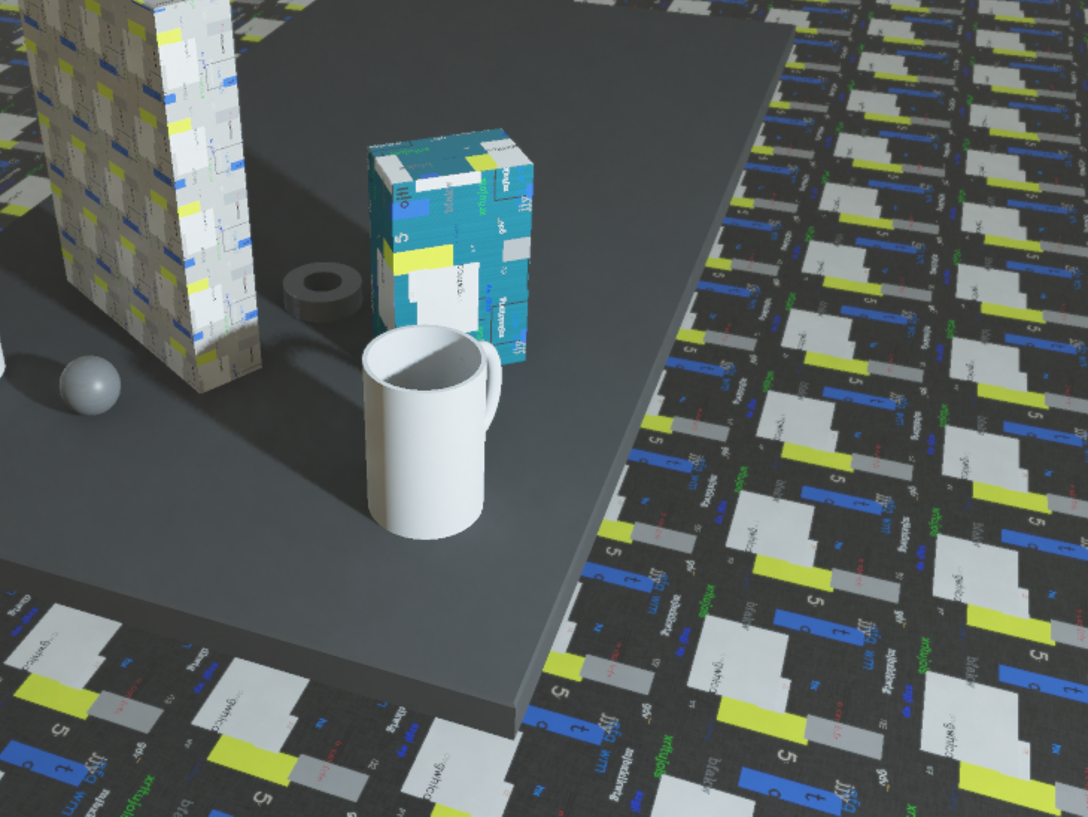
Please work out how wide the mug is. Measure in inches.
2.8
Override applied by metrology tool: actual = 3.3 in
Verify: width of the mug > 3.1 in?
yes
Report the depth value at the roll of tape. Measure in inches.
47.9
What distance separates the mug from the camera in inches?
35.6
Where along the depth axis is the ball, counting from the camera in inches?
42
